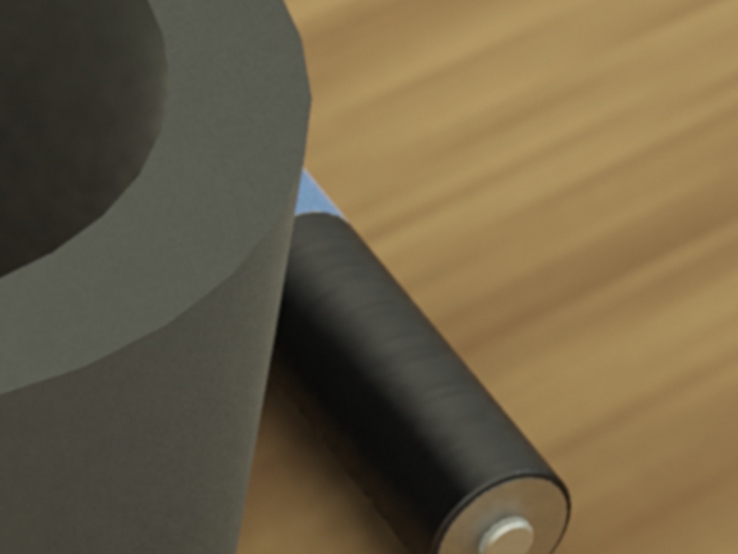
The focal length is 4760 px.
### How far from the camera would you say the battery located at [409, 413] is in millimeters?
413 mm.

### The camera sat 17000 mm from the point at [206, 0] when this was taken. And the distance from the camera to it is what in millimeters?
17000 mm can't be right. It looks like about 396 mm.

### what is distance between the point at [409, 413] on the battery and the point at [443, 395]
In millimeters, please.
4 mm.

